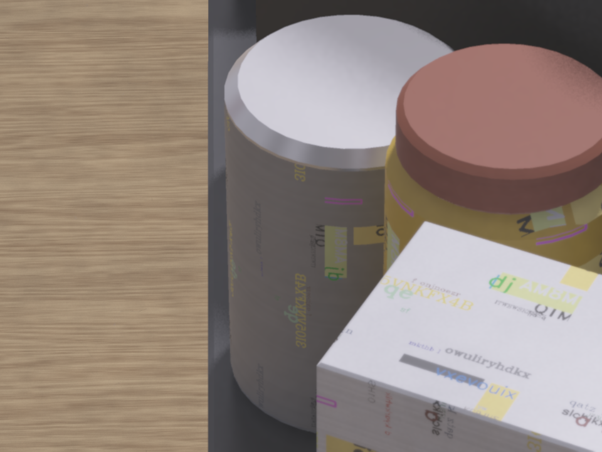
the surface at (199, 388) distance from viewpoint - 86.9 inches
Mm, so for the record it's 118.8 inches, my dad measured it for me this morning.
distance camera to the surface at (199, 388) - 118.8 inches
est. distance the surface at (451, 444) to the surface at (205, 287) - 84.6 inches
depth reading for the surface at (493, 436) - 38.7 inches
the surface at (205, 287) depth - 123.5 inches
